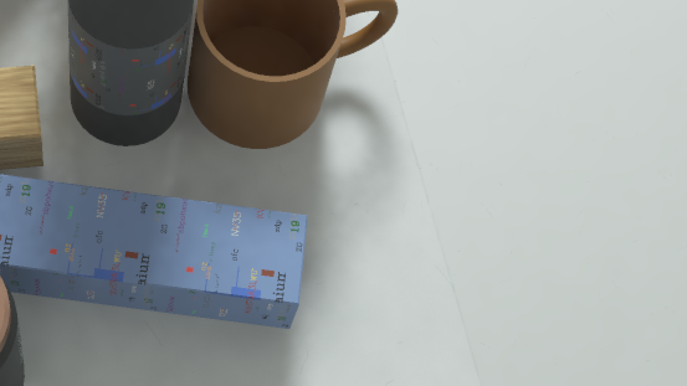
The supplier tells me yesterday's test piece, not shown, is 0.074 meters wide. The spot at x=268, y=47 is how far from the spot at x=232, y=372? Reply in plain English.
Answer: Around 0.183 meters.
